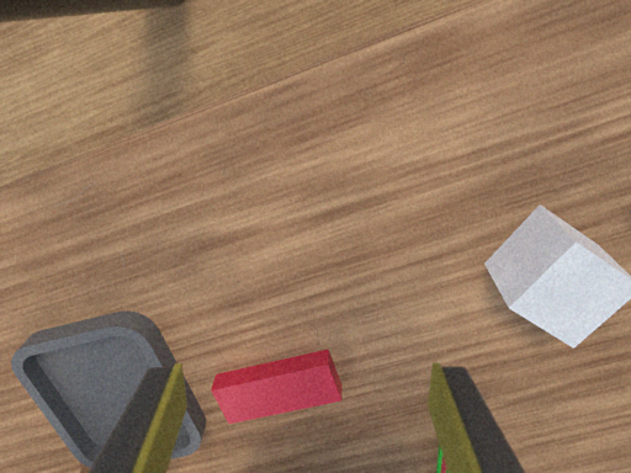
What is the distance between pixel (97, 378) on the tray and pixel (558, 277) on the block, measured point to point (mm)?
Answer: Approx. 267 mm.
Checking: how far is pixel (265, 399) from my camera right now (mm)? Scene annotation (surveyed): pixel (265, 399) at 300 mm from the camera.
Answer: 300 mm.
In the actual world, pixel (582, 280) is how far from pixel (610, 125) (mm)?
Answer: Approx. 76 mm.
